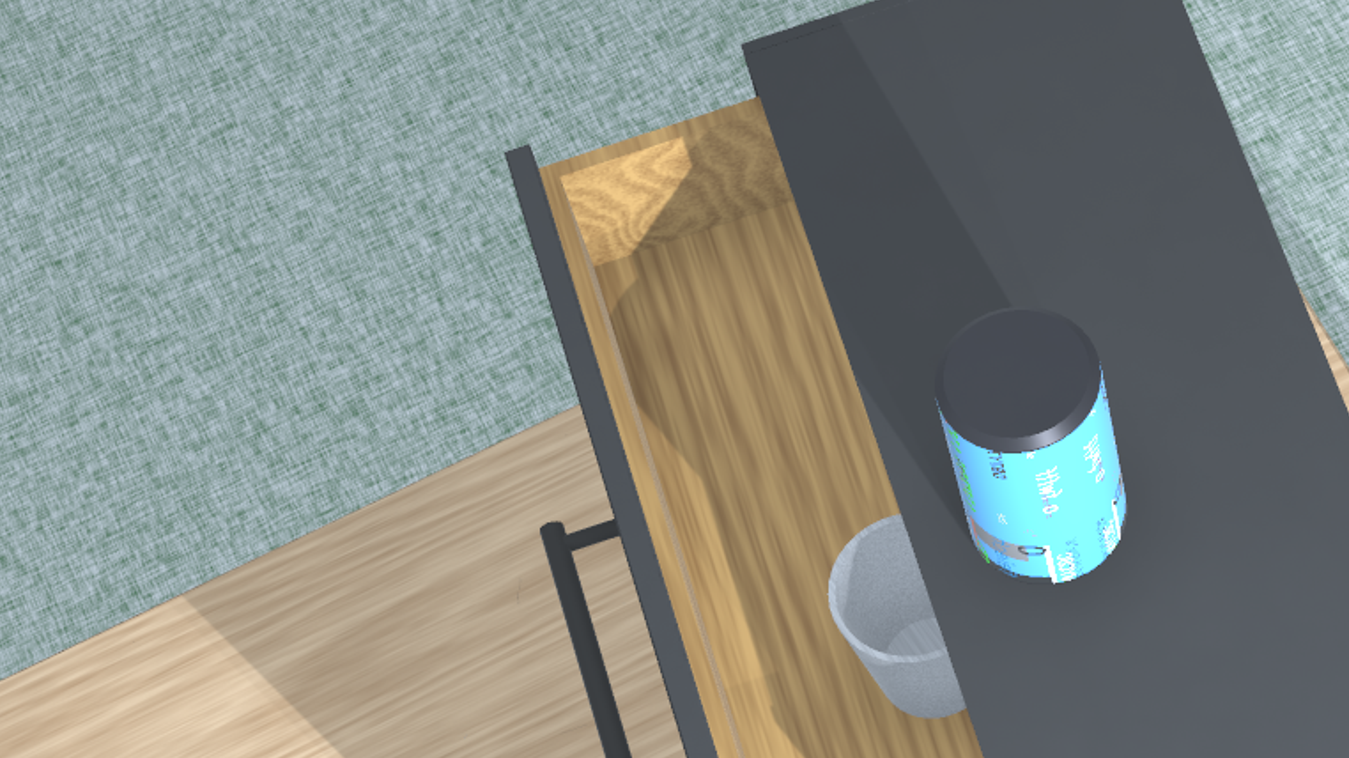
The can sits 1.71 m from the camera.
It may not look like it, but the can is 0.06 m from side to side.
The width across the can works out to 0.06 m.
